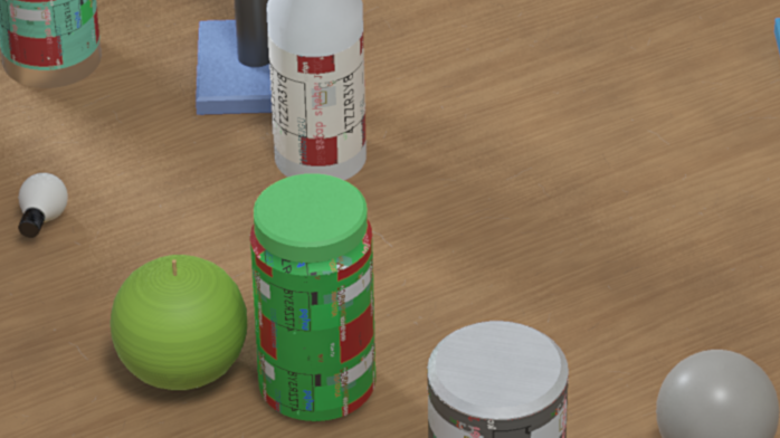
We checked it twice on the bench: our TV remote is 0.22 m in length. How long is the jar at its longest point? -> 0.14 m.
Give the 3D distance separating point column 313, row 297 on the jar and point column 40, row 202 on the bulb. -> 0.26 m.
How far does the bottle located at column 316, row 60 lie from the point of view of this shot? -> 1.65 m.
